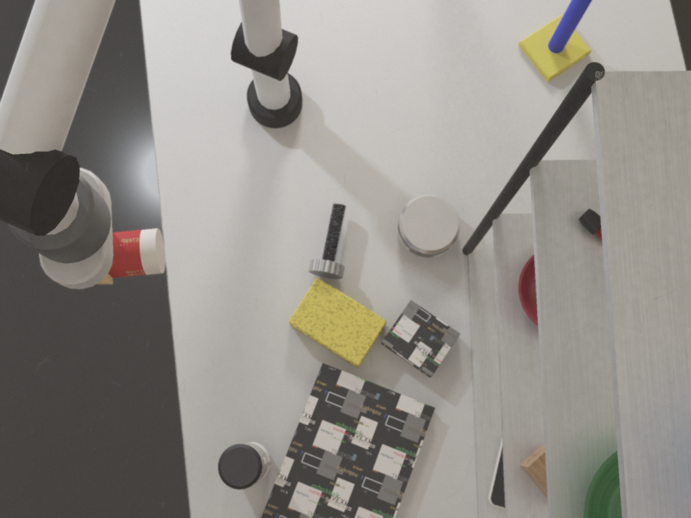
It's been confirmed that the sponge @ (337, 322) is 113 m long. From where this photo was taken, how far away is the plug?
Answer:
Roughly 751 millimeters.
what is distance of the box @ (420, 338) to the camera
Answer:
Roughly 1121 millimeters.
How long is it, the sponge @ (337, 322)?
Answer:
About 113 millimeters, going by the photo. Is 113 m a typo?
